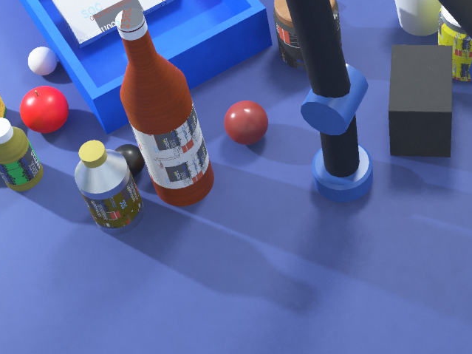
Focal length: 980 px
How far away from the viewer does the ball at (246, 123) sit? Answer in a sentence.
That's 1.23 m.
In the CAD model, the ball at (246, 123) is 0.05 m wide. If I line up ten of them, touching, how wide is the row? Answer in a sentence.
That would be 0.5 m.
